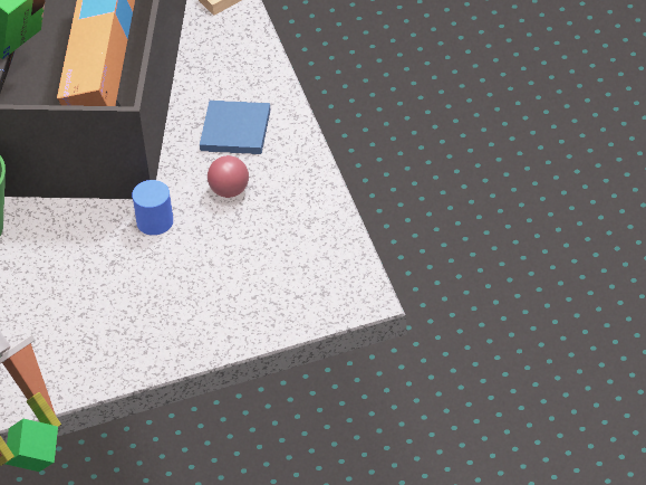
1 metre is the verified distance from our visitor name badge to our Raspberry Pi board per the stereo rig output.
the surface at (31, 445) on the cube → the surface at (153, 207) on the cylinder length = 0.4 metres
